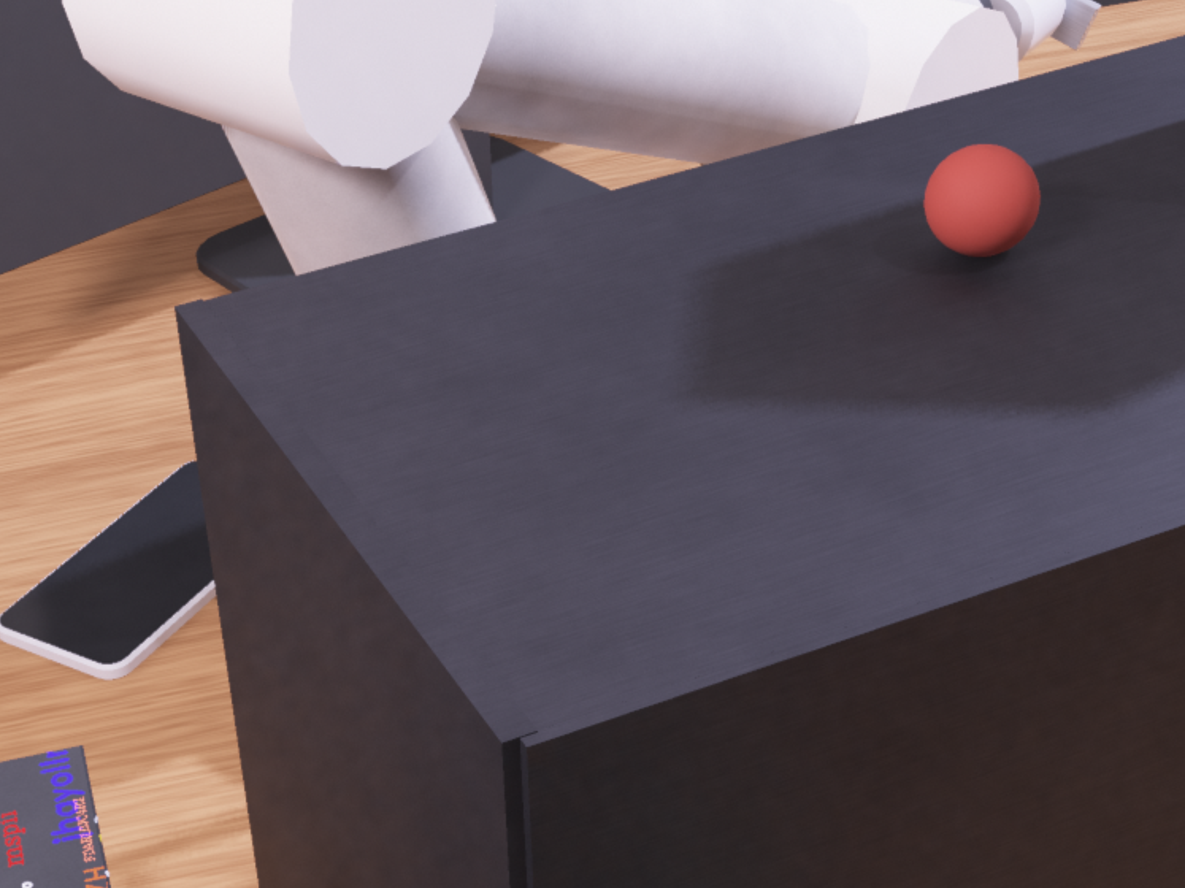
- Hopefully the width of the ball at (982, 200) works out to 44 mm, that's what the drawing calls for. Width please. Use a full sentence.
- The true width of the ball at (982, 200) is 32 mm.
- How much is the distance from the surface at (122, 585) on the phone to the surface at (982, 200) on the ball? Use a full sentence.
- The surface at (122, 585) on the phone and the surface at (982, 200) on the ball are 472 mm apart.
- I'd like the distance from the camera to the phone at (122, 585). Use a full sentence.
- The z-distance from the camera to the phone at (122, 585) is 1003 mm.
